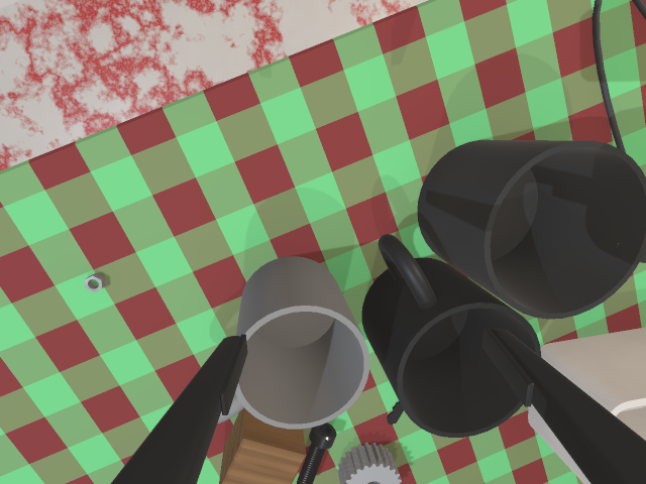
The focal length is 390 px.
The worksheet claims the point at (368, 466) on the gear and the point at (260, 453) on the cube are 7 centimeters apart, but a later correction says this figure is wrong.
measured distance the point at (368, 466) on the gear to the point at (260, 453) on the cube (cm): 8.9
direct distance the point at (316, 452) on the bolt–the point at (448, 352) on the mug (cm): 12
